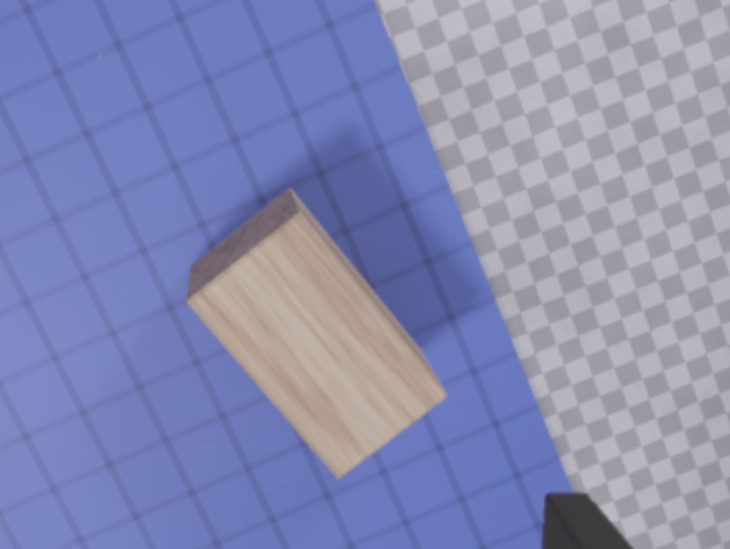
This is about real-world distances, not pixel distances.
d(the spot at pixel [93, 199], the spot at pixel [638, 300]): 21 cm
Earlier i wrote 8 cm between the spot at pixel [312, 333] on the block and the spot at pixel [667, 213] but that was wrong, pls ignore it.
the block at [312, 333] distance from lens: 32 cm
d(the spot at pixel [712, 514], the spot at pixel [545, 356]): 10 cm
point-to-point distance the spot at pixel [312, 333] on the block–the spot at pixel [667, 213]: 15 cm
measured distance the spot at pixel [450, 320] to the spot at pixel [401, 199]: 5 cm
